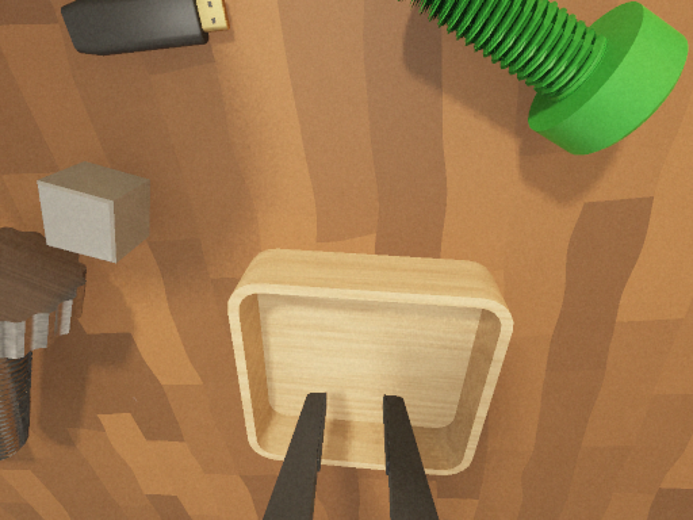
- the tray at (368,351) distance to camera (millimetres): 154
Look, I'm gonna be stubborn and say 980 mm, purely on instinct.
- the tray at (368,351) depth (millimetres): 154
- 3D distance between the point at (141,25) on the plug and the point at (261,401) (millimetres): 137
